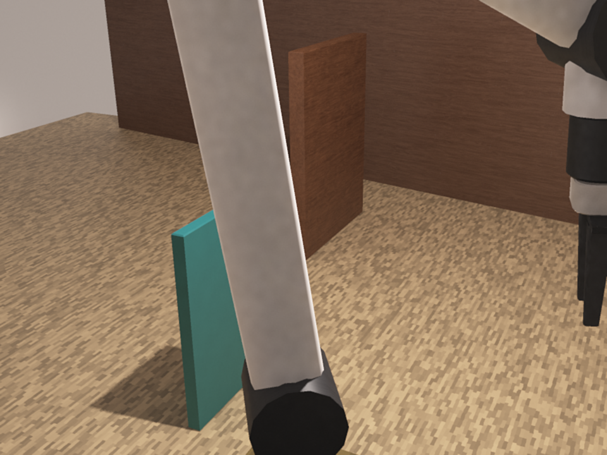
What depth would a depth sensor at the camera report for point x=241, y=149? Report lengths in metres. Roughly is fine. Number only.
0.51
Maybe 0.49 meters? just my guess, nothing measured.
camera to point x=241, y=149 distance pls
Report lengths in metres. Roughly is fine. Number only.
0.51
